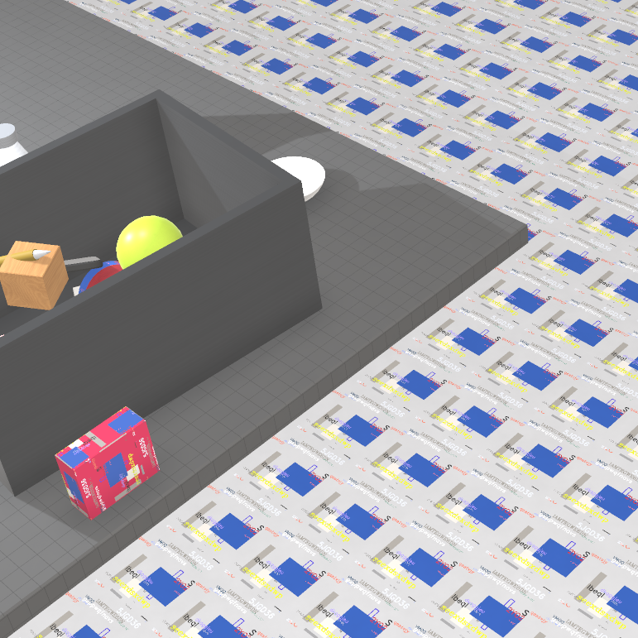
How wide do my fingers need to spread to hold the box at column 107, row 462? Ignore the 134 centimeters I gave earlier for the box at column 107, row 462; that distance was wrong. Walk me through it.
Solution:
Distance from the camera ≈ 134.1 cm
Endpoints: (68, 491), (149, 434)
Span in the image = sqrt((149 - 68)^2 + (491 - 434)^2) = 99 px
Focal length ≈ 1430 px
Physical span = distance from the camera * span in the image / focal length = 134.1 * 99 / 1430 = 9.3 cm
